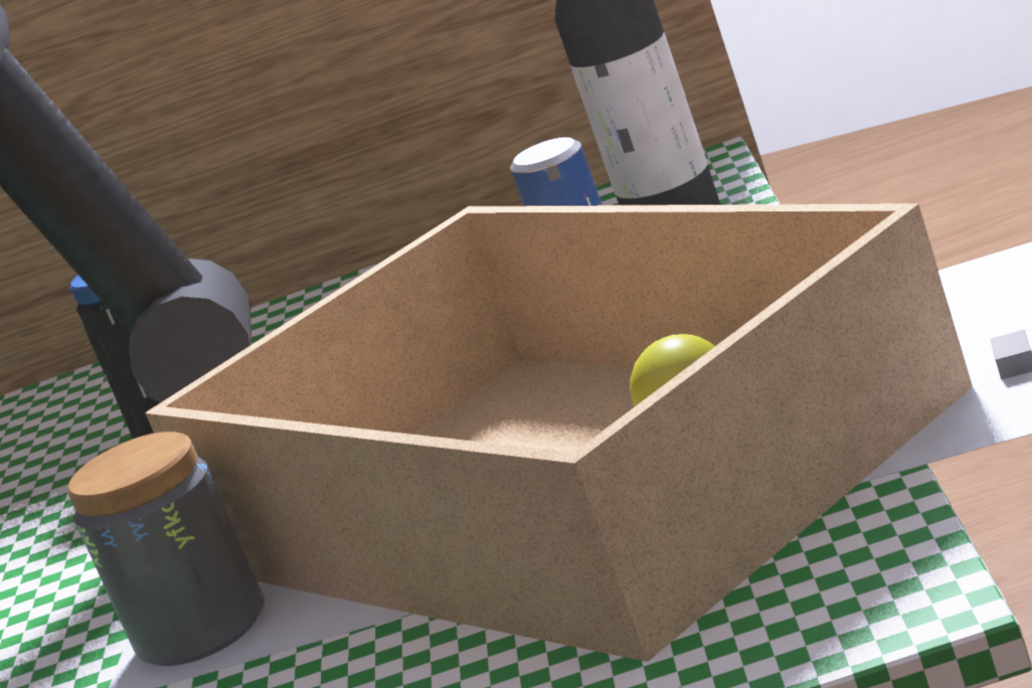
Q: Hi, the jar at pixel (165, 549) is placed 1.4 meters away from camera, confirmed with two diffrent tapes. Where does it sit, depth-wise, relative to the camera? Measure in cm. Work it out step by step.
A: Distance from the camera ≈ 140.0 cm (as stated)
So the depth is 140.0 cm.
